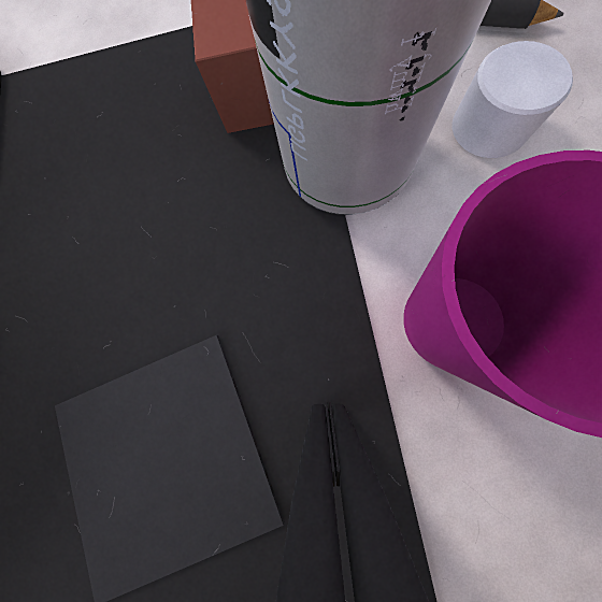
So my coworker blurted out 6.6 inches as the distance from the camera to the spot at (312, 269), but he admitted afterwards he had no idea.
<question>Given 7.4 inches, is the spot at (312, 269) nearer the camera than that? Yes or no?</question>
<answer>Yes.</answer>
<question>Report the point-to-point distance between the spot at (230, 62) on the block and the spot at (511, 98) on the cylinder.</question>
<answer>5.2 inches.</answer>
